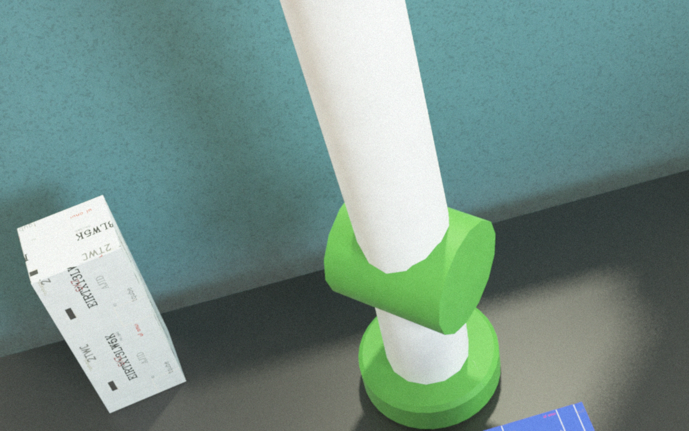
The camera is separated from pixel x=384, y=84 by 27.4 in.
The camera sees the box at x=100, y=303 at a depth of 37.1 in.
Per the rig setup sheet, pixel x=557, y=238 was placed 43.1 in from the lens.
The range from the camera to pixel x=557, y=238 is 43.1 in.
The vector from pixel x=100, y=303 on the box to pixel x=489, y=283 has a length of 14.3 in.
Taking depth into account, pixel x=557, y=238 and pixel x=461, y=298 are 9.9 in apart.
